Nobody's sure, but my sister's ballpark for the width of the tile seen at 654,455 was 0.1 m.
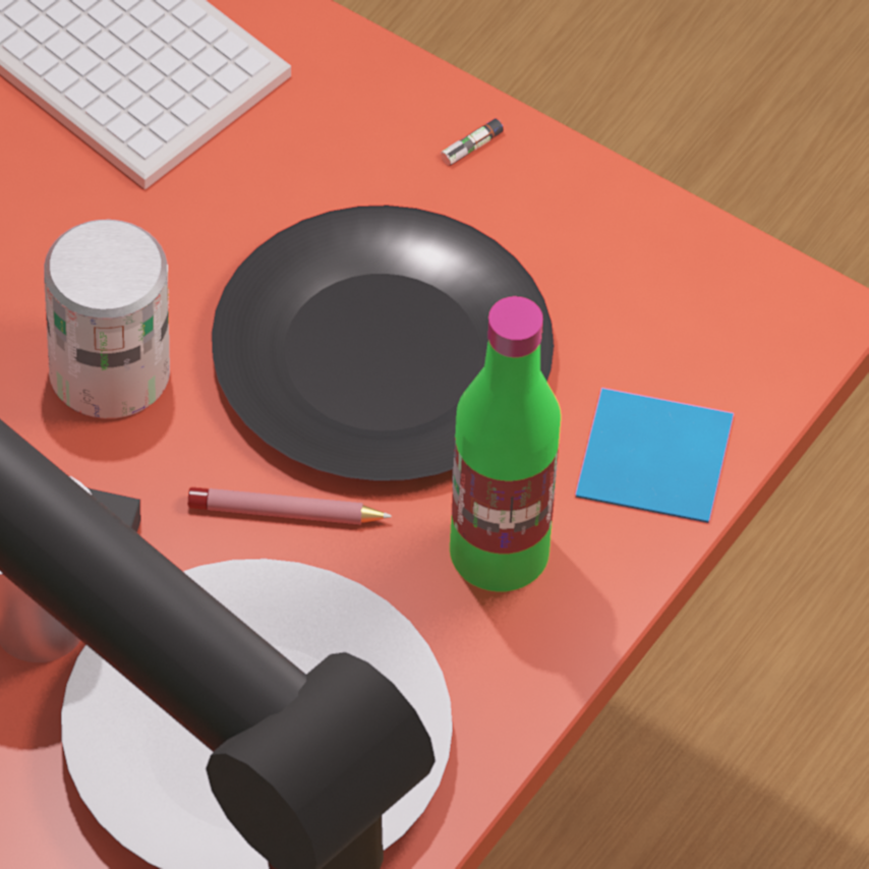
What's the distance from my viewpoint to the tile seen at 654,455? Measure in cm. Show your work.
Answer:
Actual span ~ 8.1 cm
Edges: (588, 442), (720, 468)
Span in the image = sqrt((720 - 588)**2 + (468 - 442)**2) = 135 px
Focal length ~ 5100 px
Depth = focal length * actual span / span in the image = 5100 * 8.1 / 135 = 306.0 cm
